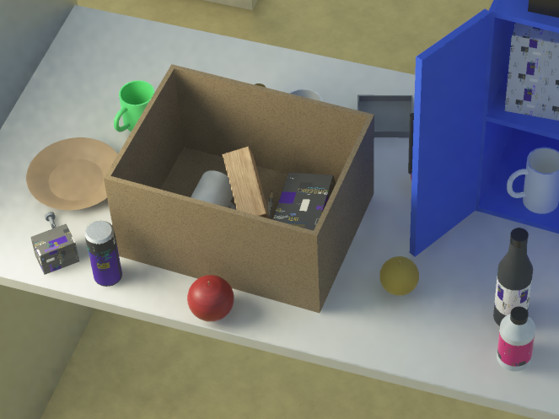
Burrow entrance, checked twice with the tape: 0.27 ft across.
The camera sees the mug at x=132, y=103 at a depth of 10.7 ft.
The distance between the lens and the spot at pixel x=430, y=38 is 15.1 ft.
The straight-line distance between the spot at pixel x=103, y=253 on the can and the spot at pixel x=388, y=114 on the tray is 2.2 ft.
